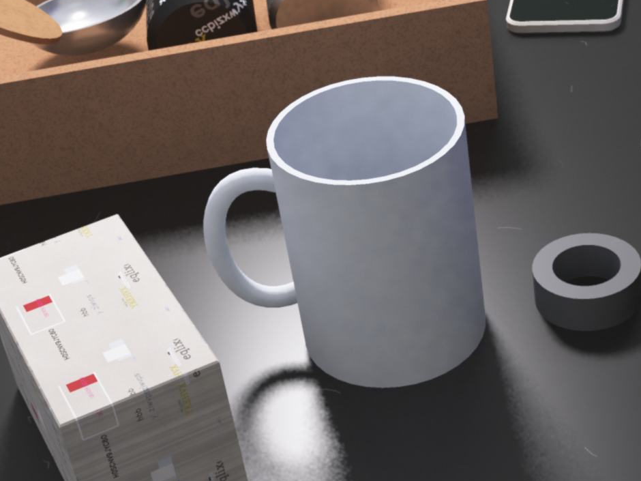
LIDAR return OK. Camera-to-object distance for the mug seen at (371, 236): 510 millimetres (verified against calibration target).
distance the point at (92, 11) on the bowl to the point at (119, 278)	286 millimetres
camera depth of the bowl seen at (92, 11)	780 millimetres
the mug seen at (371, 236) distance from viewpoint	510 millimetres
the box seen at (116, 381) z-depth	484 millimetres
